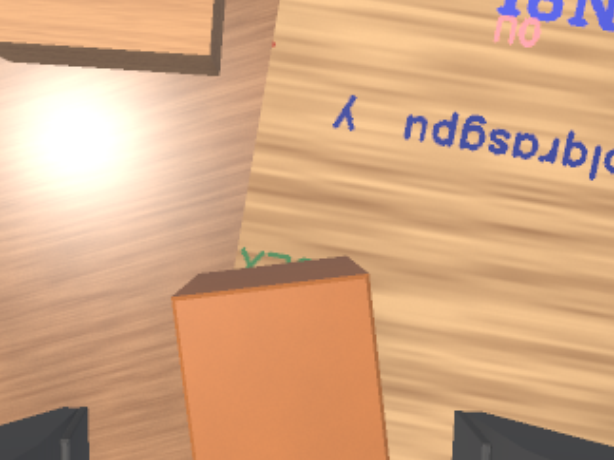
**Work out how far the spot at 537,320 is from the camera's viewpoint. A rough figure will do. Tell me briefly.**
The depth of the spot at 537,320 is 30 cm.

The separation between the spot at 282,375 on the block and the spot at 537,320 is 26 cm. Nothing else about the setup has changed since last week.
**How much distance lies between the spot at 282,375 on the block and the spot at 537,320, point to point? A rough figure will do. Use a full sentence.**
A string stretched from the spot at 282,375 on the block to the spot at 537,320 would measure 26 cm.

